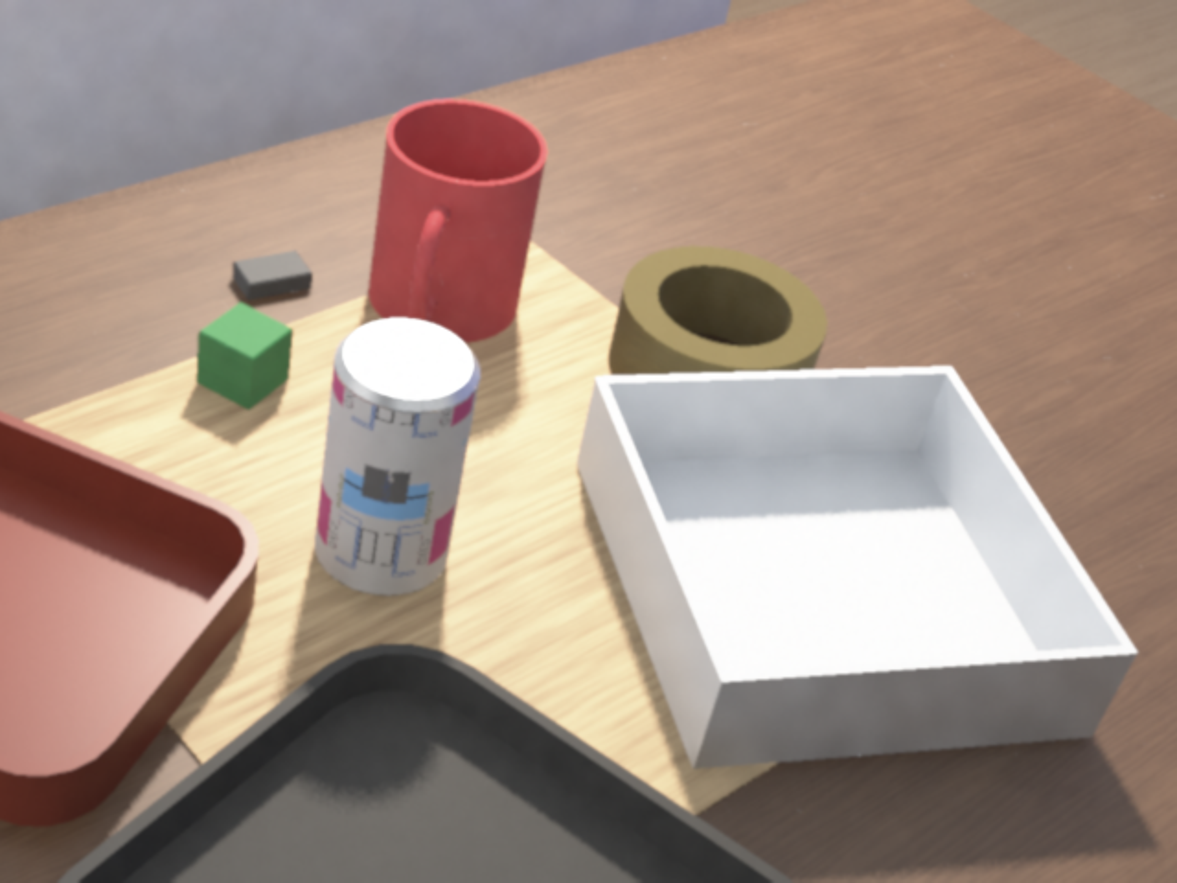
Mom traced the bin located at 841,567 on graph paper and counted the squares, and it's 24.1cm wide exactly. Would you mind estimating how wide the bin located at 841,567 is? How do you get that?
Physical size ≈ 24.1 cm (your figure)
So the width is 24.1 cm.
